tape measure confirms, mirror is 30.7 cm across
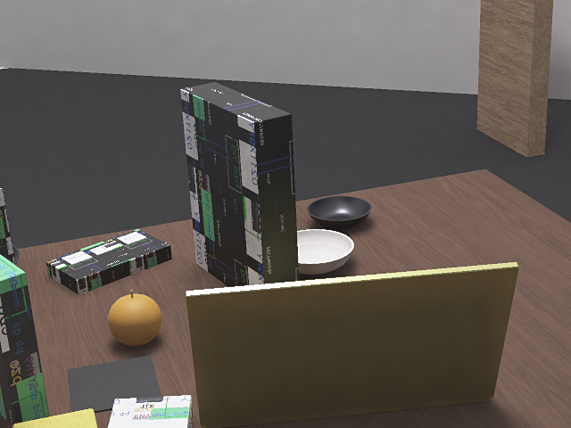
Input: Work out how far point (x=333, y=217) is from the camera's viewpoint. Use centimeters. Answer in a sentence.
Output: The depth at point (x=333, y=217) is 159.6 centimeters.
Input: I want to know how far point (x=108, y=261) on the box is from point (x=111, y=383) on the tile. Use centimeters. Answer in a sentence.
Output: The vector from point (x=108, y=261) on the box to point (x=111, y=383) on the tile has a length of 29.8 centimeters.
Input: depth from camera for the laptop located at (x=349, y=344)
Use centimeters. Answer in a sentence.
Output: The depth of the laptop located at (x=349, y=344) is 101.4 centimeters.
